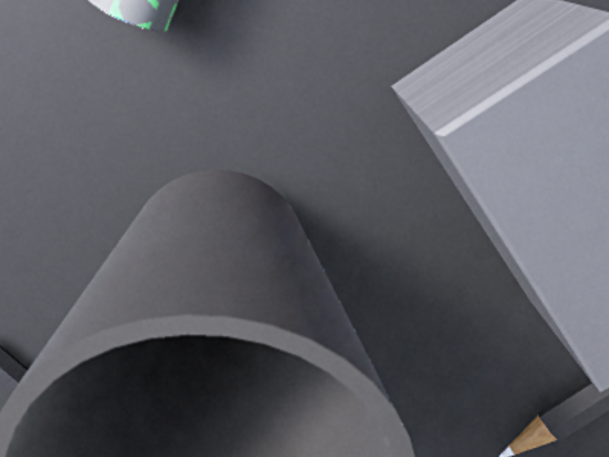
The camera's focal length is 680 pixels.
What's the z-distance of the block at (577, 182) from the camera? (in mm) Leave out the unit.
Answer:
133
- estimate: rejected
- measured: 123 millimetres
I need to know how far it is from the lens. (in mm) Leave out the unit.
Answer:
123
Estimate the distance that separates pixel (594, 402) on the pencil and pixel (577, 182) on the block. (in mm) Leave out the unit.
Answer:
84
